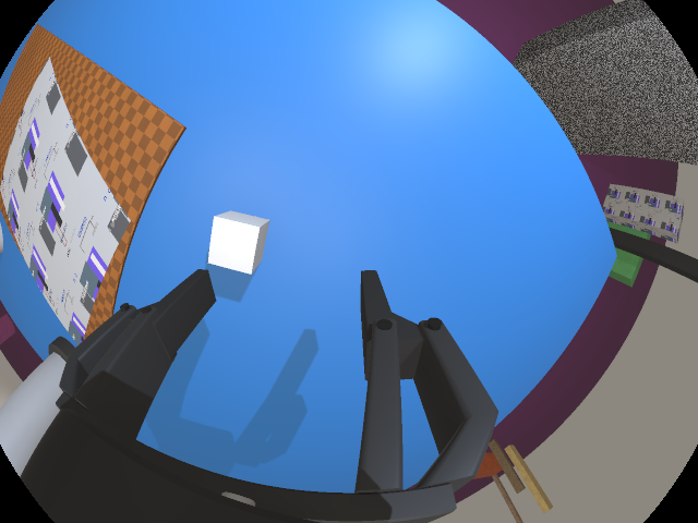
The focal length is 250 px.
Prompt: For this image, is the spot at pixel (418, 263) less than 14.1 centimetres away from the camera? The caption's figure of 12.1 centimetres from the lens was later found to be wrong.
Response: No

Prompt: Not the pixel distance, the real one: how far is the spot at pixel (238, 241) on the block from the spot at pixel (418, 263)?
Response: 11.7 centimetres

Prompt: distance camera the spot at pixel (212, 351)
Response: 17 centimetres

